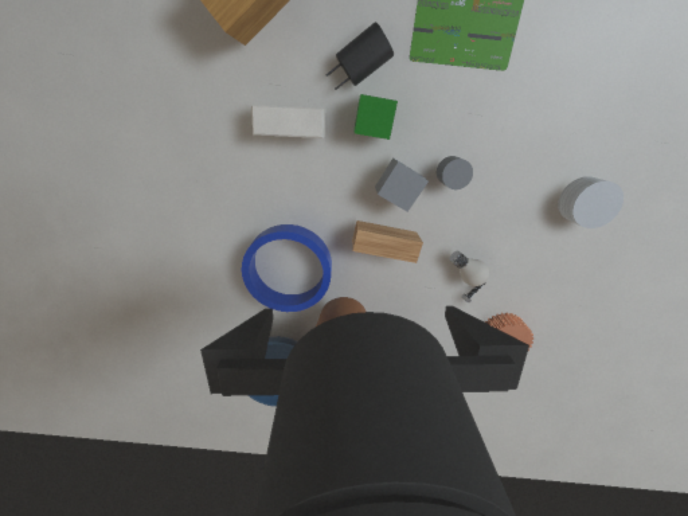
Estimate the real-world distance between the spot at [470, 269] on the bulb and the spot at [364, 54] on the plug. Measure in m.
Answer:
Around 0.221 meters
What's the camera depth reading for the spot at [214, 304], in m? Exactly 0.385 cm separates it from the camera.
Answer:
0.385 cm can't be right. It looks like about 0.385 meters.
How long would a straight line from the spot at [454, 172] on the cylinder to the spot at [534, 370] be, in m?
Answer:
Around 0.288 meters
